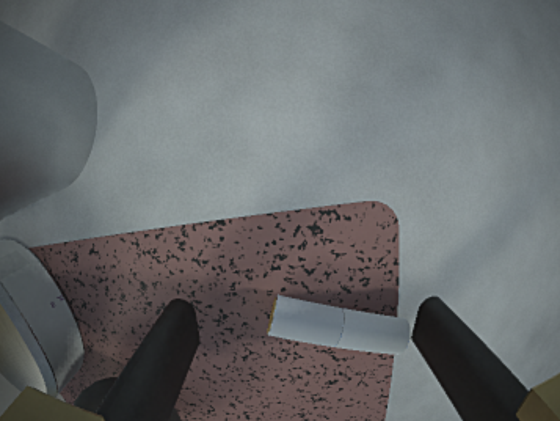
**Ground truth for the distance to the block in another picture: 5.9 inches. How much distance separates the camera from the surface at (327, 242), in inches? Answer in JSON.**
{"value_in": 3.5}

